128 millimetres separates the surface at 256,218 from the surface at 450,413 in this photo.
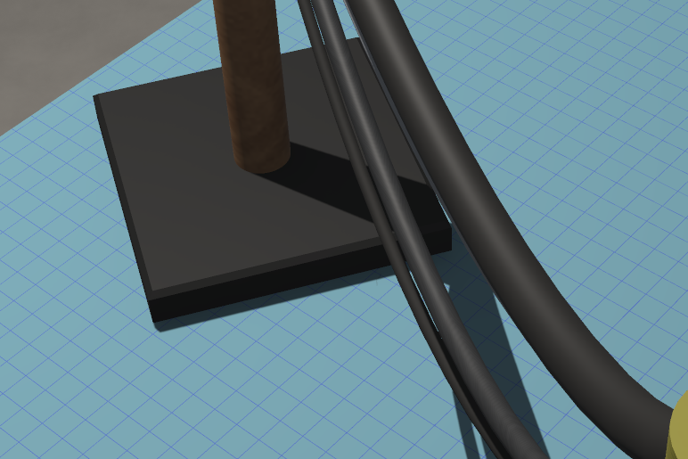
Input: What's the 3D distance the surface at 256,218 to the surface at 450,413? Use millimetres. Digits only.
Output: 128
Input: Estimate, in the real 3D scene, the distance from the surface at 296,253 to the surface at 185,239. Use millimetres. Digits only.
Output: 50
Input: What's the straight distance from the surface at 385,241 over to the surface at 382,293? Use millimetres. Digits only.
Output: 218
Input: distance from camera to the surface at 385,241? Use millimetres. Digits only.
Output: 499
